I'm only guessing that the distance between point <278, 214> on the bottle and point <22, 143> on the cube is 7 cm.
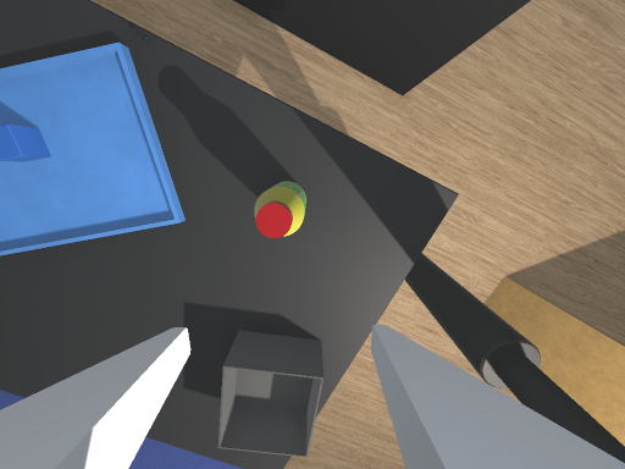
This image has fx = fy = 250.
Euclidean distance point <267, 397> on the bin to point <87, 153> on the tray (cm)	43
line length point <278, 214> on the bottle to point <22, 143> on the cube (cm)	31
